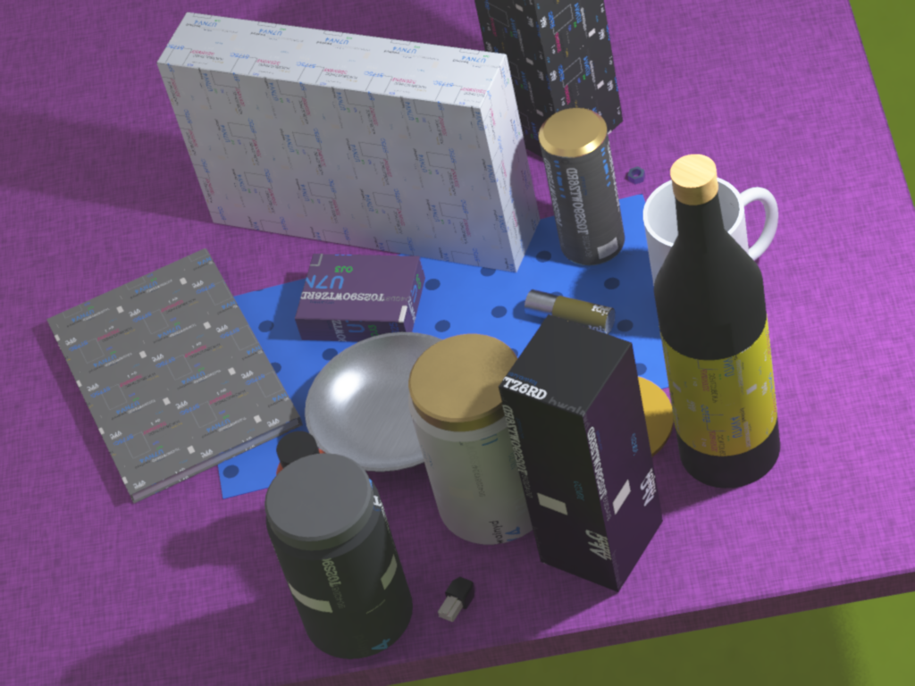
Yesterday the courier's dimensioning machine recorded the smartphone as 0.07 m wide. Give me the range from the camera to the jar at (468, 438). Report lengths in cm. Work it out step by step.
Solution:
Physical size ~ 6.8 cm
Endpoints: (419, 444), (510, 436)
Size in pixels = sqrt((510 - 419)**2 + (444 - 436)**2) = 91 px
Focal length ~ 2420 px
Distance = focal length * physical size / size in pixels = 2420 * 6.8 / 91 = 180.8 cm
